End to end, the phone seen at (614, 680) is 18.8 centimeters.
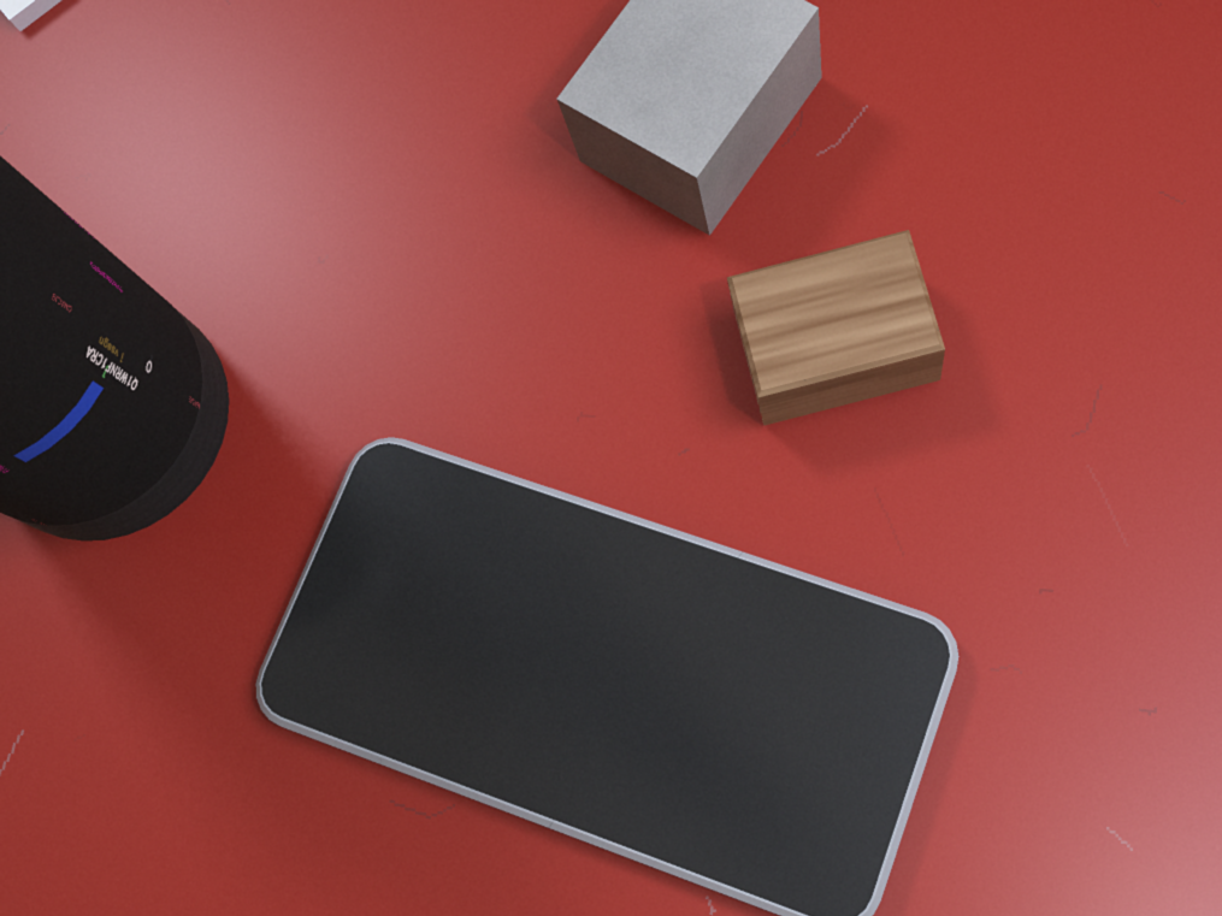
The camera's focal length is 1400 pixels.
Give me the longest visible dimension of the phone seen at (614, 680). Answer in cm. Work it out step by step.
Actual size = 18.8 cm, as given
There's nothing to calculate: the length is 18.8 cm.
